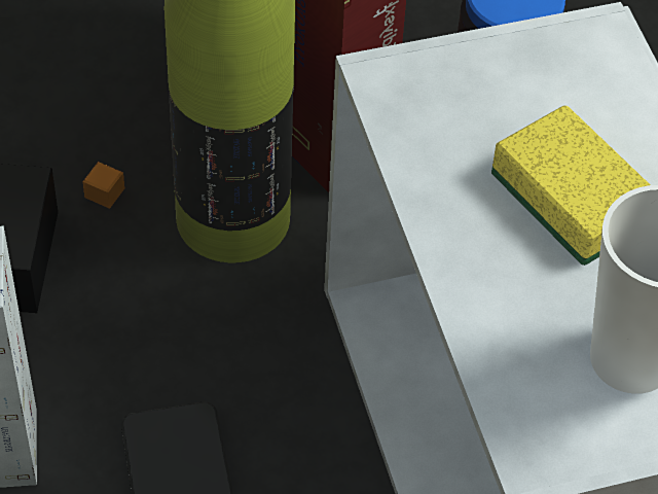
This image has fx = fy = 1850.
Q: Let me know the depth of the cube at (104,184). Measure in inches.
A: 55.7
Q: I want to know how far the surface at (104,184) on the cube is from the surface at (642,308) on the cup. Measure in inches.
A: 22.4
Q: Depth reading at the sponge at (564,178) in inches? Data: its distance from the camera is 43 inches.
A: 43
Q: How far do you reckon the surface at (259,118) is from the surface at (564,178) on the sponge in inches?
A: 10.5
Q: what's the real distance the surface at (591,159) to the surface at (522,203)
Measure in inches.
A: 1.9
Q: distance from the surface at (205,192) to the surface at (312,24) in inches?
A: 5.7
